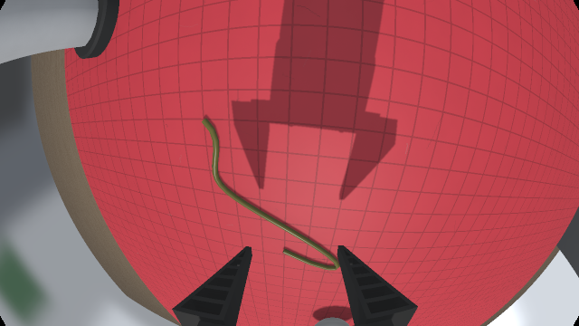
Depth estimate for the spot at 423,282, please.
19.7 centimetres

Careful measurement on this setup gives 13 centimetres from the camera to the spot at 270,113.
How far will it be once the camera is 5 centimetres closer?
8 centimetres

